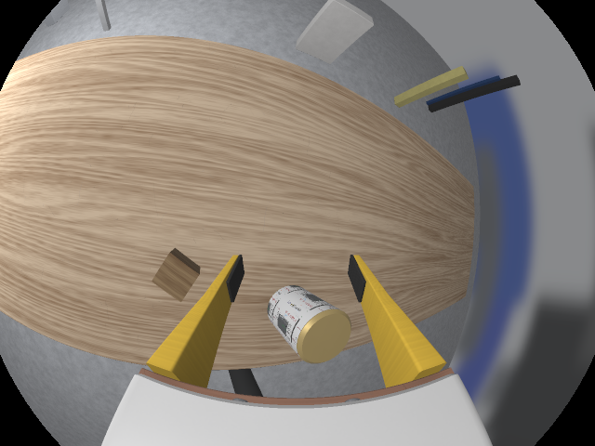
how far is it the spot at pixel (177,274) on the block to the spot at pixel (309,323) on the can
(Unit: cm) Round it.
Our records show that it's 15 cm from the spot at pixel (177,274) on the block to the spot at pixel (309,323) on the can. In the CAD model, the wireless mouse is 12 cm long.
As the crow flies, the spot at pixel (177,274) on the block to the spot at pixel (309,323) on the can is 15 cm.

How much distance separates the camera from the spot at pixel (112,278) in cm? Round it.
In camera coordinates, the spot at pixel (112,278) has a depth of 18 cm.

